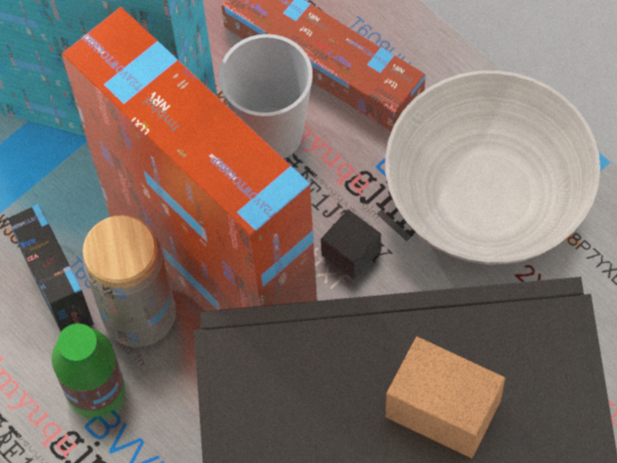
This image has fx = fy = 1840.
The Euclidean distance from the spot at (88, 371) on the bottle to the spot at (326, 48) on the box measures 0.36m.
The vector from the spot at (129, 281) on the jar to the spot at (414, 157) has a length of 0.29m.
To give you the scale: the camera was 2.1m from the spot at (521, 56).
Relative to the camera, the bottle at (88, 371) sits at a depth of 1.32m.
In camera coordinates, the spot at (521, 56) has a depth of 2.1m.
